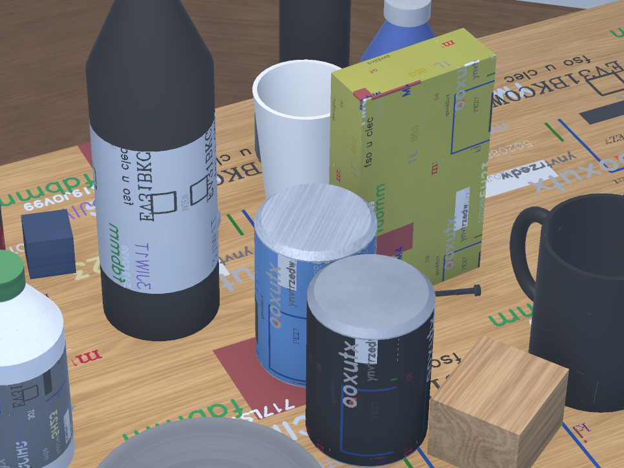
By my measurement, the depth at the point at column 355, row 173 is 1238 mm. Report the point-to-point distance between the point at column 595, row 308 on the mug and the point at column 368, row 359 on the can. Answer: 145 mm
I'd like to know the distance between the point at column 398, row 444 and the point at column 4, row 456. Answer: 229 mm
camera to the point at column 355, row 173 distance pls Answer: 1238 mm
